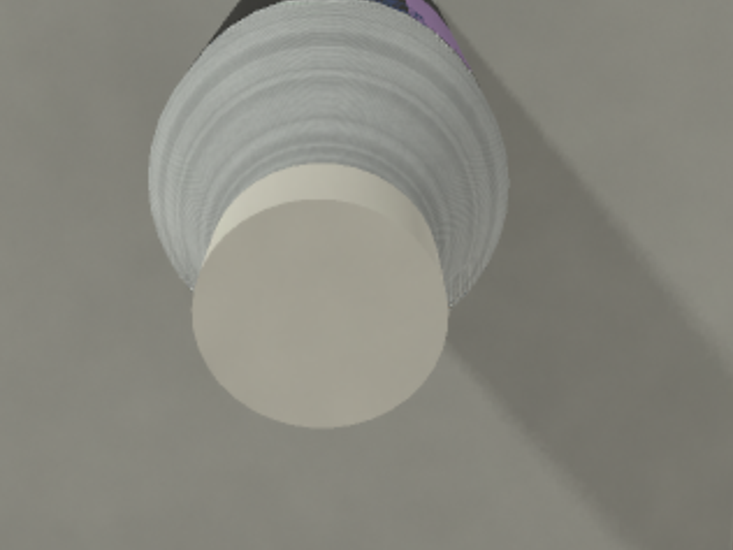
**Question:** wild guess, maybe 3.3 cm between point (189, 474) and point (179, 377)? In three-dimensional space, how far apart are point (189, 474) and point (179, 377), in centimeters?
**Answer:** 3.5 cm

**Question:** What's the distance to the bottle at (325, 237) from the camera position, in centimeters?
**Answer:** 10.5 cm

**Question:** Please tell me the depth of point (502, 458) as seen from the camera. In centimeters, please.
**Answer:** 29 cm

